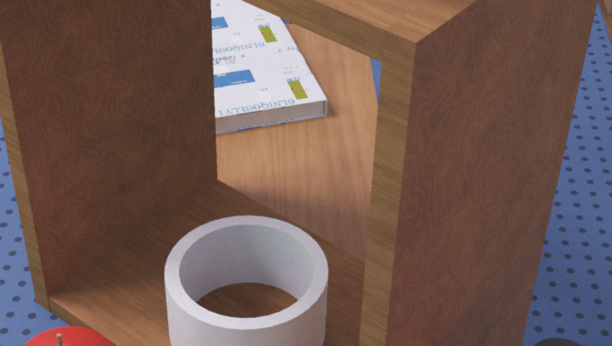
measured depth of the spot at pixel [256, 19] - 901 millimeters
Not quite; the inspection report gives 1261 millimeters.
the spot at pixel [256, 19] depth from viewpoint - 1261 millimeters
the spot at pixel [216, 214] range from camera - 990 millimeters
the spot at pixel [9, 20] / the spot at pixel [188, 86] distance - 221 millimeters
